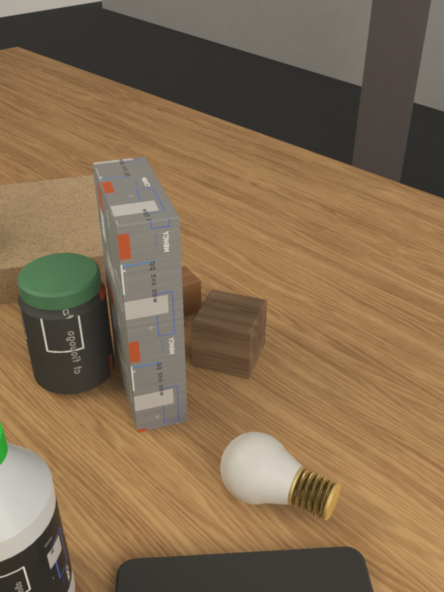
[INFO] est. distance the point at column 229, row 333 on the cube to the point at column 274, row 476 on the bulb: 137 mm.
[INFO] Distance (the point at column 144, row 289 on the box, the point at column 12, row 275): 241 mm.
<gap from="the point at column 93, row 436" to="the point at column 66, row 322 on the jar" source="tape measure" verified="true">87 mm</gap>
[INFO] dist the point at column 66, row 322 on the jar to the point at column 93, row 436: 87 mm.
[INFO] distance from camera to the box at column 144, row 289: 412 mm.
